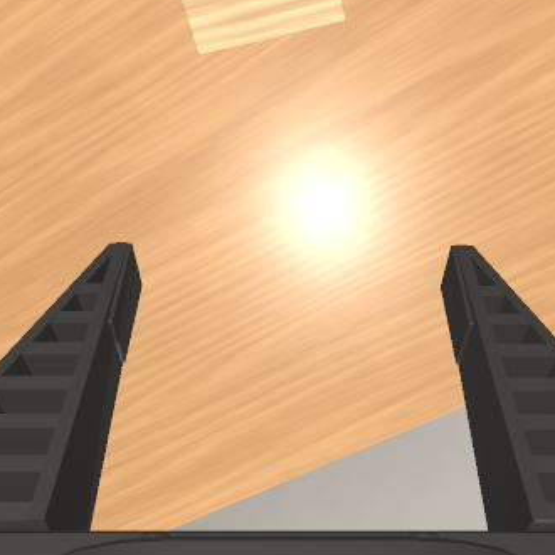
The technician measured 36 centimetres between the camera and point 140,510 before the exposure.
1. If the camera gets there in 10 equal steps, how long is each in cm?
3.6 centimetres
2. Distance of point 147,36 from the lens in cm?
20.7 centimetres
